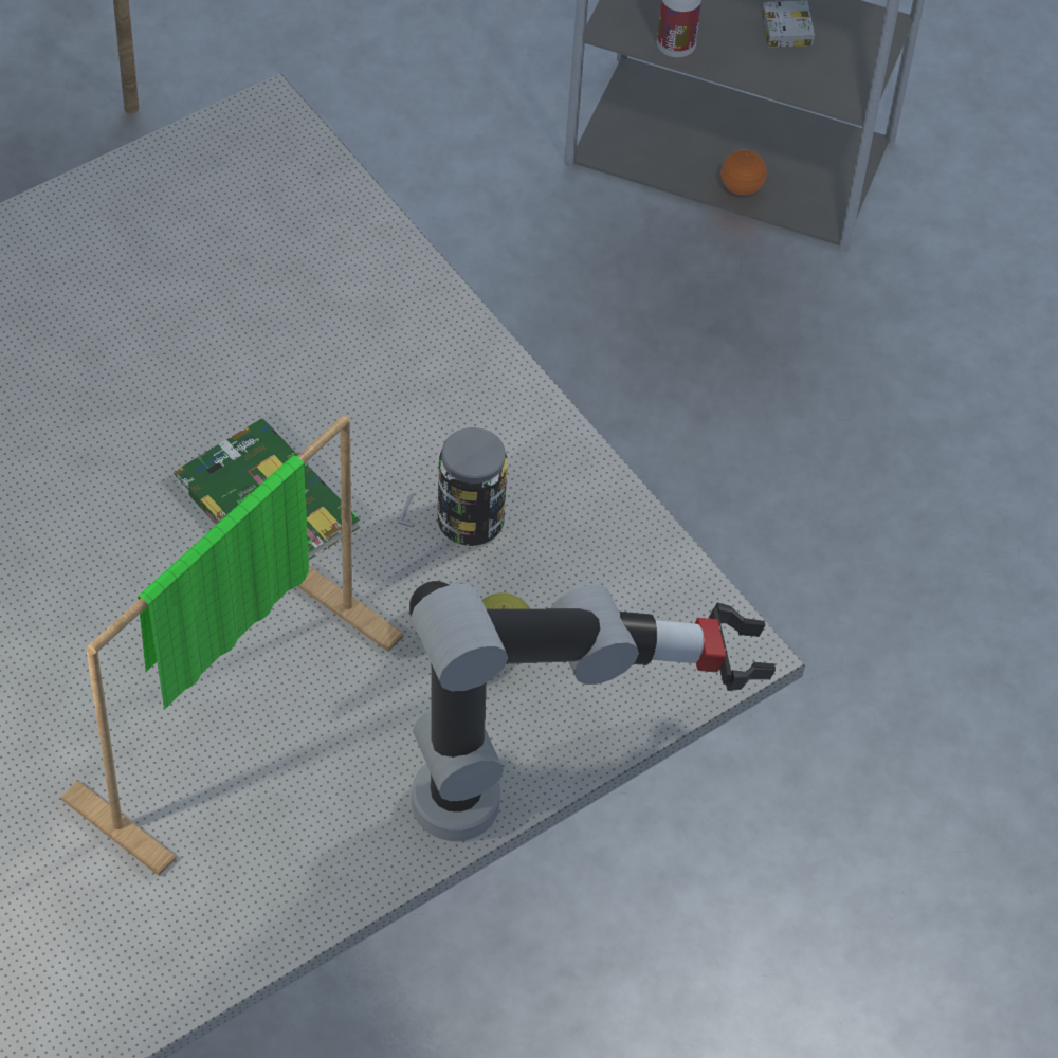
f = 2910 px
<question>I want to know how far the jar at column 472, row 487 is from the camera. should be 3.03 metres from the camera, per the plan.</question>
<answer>Roughly 3.64 metres.</answer>
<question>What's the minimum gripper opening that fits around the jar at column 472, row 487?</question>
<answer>Roughly 0.08 metres.</answer>
